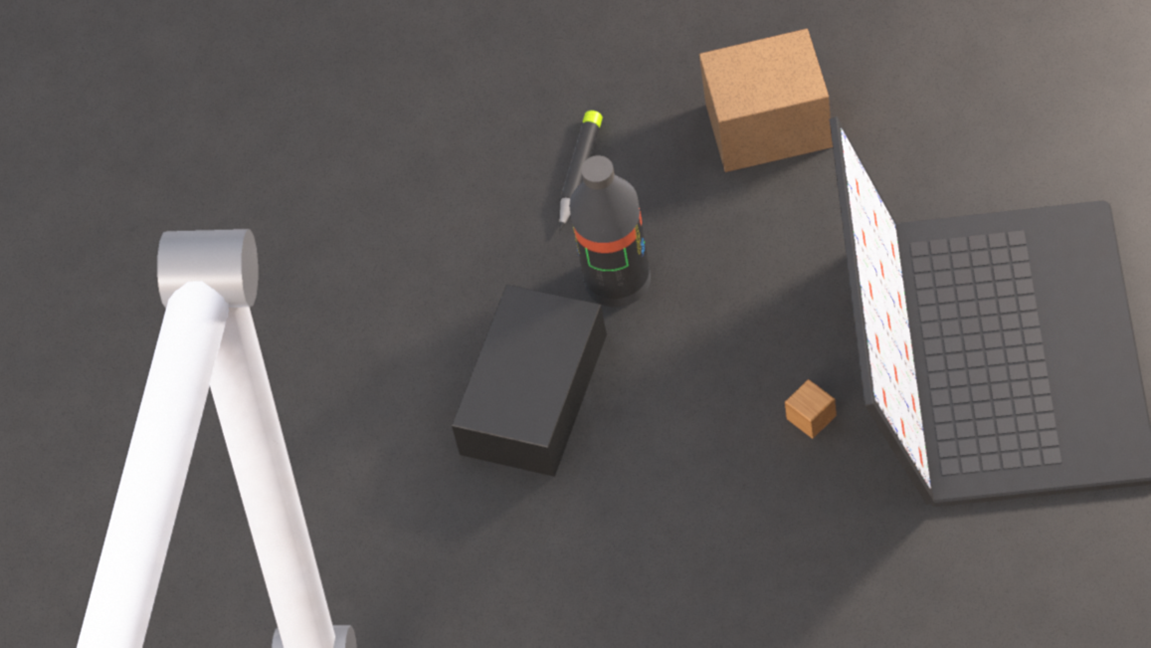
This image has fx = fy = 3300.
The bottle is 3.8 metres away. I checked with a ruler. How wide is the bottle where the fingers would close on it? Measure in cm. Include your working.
Distance ~ 380.0 cm (your figure)
Opposite edges: (575, 237), (642, 225)
Apparent size = sqrt((642 - 575)**2 + (237 - 225)**2) = 68 px
Real size = distance * apparent size / focal length = 380.0 * 68 / 3300 = 7.8 cm
